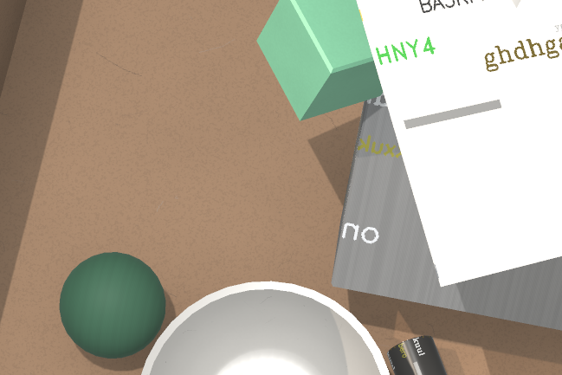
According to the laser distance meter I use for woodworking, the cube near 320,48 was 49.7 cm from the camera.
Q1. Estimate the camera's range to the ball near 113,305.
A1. 55.4 cm

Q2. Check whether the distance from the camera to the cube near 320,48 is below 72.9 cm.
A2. yes

